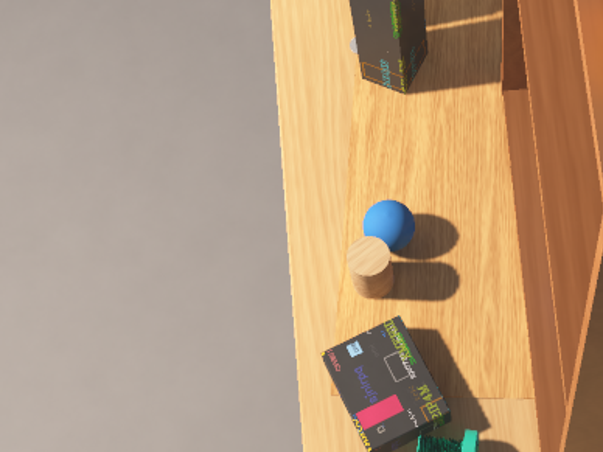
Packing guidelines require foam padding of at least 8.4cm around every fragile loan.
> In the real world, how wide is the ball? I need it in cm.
That'd be about 4.1cm.
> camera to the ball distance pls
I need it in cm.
99.8cm or so.
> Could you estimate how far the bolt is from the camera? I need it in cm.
93.2cm, roughly.
